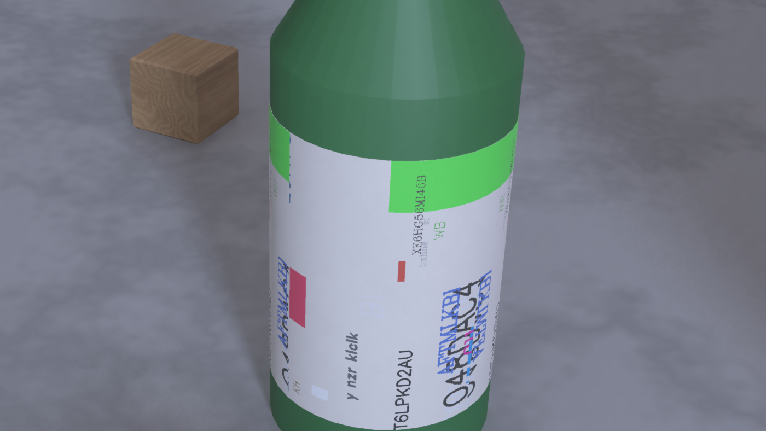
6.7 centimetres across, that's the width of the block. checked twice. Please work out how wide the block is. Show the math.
Actual size = 6.7 cm (given)
Answer: 6.7 cm
